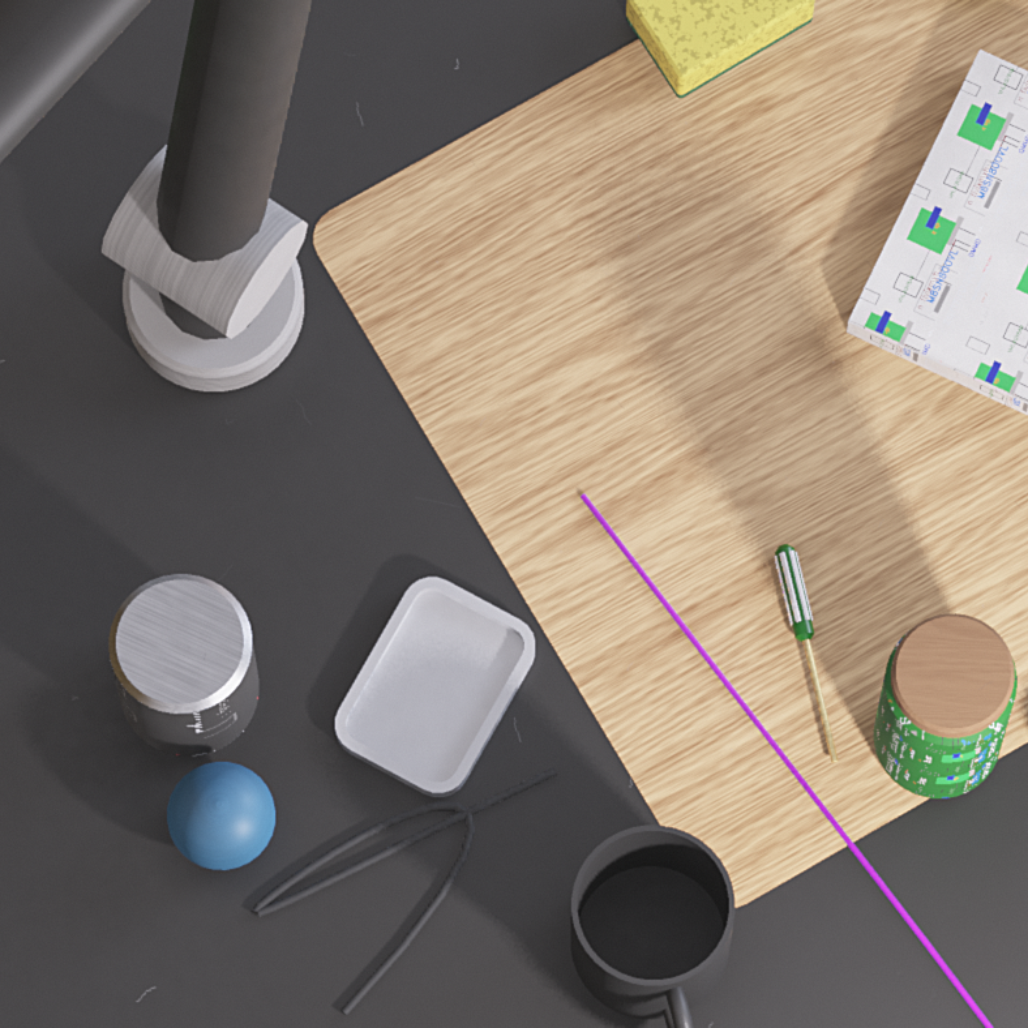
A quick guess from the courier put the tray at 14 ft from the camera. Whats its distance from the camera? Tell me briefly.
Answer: Somewhere near 12.7 ft.
